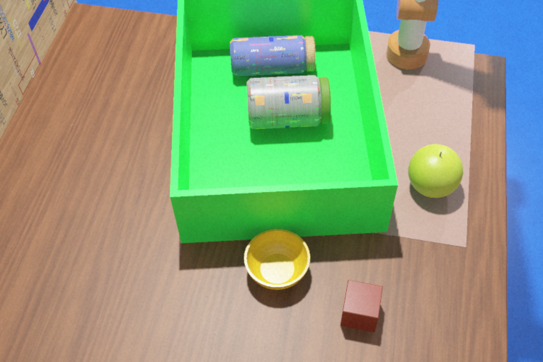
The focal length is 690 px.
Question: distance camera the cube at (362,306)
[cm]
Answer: 88.8 cm

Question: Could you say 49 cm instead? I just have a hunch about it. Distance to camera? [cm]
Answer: 88.8 cm

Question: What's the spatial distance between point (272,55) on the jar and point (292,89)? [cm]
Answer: 10.7 cm

